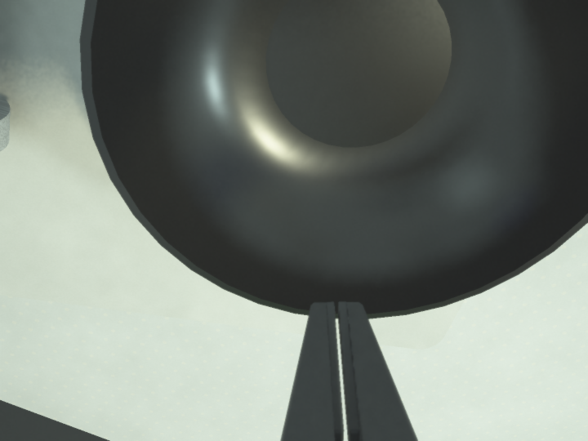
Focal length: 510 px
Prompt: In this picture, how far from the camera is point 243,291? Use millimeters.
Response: 202

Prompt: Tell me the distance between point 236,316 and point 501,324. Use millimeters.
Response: 151

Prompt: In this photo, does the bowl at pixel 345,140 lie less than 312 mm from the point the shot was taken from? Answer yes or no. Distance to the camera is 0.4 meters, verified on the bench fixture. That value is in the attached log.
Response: No.

